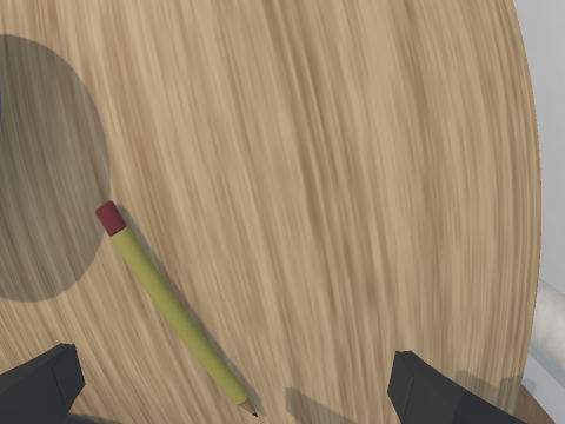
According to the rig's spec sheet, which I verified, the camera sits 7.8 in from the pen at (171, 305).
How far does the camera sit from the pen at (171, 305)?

7.8 in.

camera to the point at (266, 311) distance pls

About 8.4 in.

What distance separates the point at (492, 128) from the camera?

About 7.6 in.

